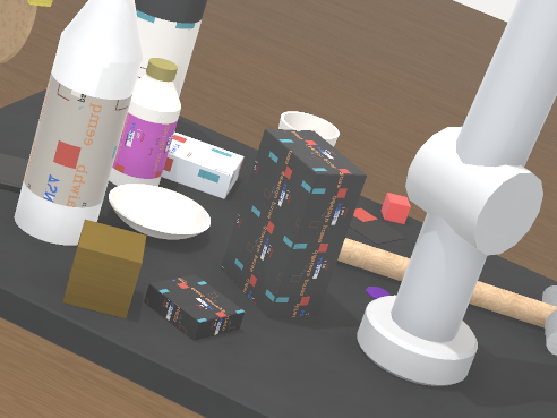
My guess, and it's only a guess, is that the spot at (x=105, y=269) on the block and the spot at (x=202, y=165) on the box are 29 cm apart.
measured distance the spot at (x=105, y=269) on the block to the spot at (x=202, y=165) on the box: 33 cm
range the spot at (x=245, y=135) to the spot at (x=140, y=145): 257 cm
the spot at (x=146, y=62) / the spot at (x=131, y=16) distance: 26 cm
